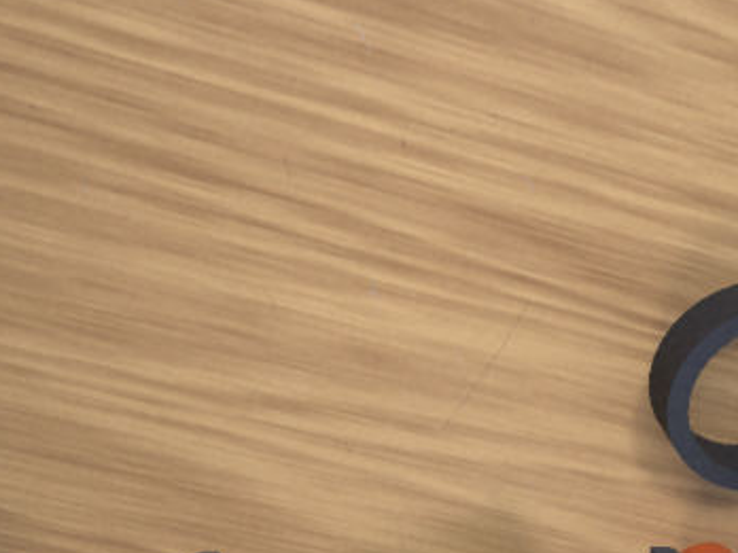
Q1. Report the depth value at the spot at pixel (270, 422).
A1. About 32.6 centimeters.

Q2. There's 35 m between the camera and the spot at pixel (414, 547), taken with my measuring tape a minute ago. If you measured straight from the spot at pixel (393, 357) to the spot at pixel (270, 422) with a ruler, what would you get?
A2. About 6.8 centimeters.

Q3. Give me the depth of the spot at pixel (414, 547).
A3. That 35 m doesn't fit this picture. I'd estimate 34.8 centimeters.

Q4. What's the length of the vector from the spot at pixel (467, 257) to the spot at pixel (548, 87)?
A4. About 7.7 centimeters.

